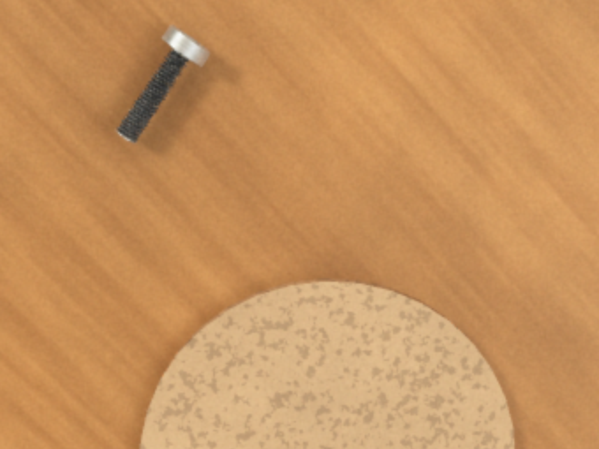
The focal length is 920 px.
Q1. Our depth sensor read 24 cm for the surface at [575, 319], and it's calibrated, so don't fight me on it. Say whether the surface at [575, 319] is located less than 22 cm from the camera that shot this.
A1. no

